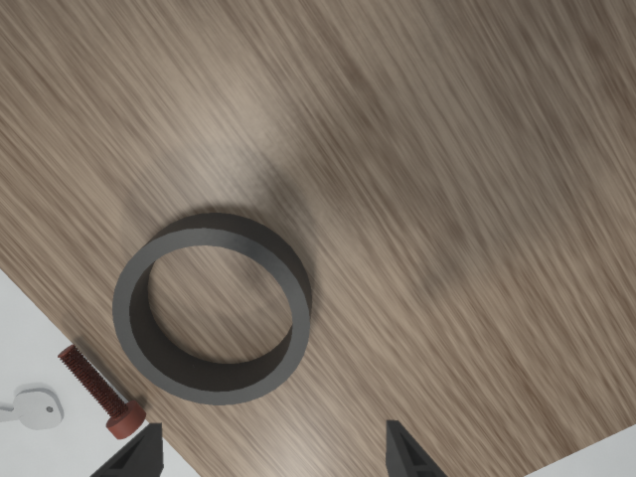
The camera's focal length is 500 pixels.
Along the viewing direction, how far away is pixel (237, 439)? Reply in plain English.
The depth of pixel (237, 439) is 28 centimetres.
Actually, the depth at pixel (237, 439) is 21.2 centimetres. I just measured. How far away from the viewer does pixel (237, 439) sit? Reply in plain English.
The distance from the camera to pixel (237, 439) is 21.2 centimetres.
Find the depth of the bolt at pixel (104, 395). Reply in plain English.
Seen from the camera, the bolt at pixel (104, 395) lies at a depth of 19.5 centimetres.
